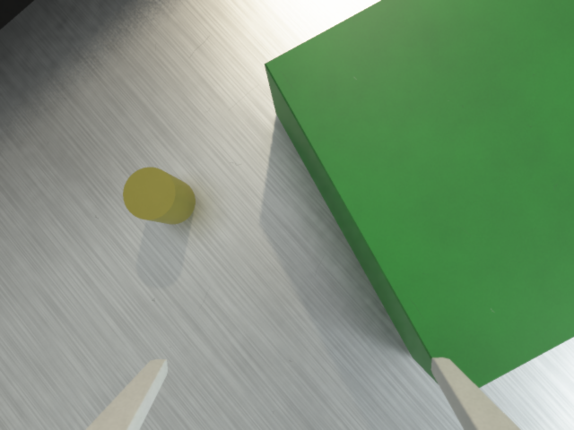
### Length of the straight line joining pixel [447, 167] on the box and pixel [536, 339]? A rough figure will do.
9 cm.

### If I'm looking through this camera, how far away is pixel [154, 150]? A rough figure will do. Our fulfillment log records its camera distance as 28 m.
28 m can't be right. It looks like about 28 cm.

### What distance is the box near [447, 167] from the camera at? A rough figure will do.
19 cm.

